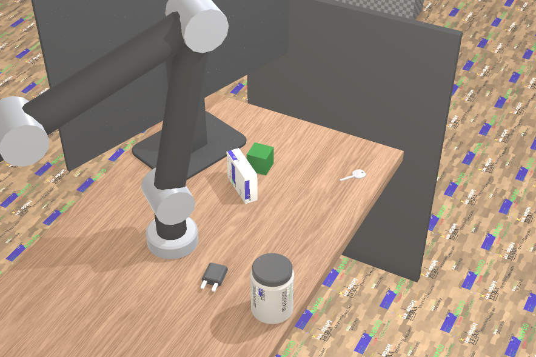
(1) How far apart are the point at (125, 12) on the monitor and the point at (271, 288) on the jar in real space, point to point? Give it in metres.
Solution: 0.58 metres.
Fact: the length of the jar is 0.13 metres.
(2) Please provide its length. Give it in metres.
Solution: 0.13 metres.
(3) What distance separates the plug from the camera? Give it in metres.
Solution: 1.62 metres.
